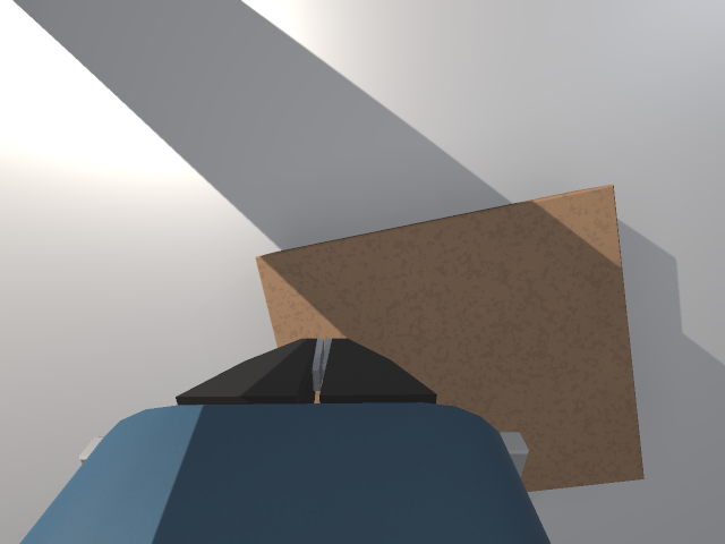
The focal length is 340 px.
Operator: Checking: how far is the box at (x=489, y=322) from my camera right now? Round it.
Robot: around 14 cm
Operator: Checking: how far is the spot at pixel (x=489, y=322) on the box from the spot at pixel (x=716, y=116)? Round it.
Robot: around 14 cm
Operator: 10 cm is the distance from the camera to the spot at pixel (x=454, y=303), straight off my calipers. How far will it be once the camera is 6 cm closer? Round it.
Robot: 4 cm
